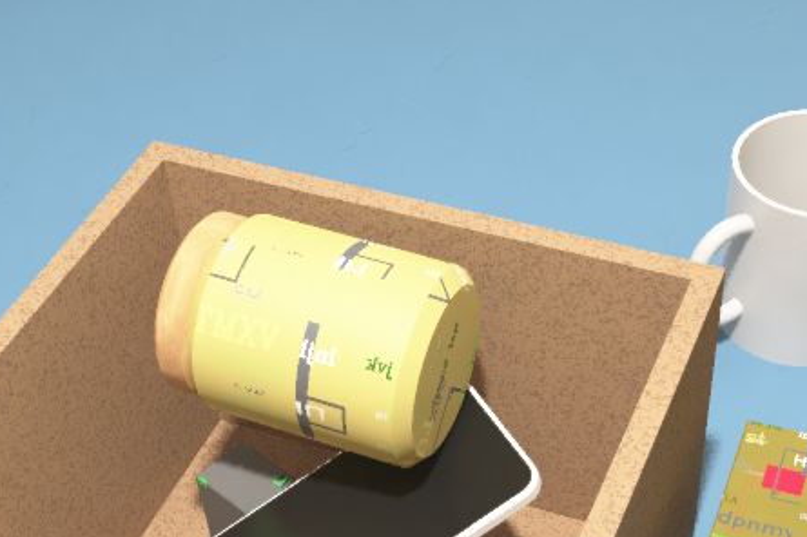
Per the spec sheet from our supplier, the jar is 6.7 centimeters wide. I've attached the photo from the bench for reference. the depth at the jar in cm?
48.2 centimeters
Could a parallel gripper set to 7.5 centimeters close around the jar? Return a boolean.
true
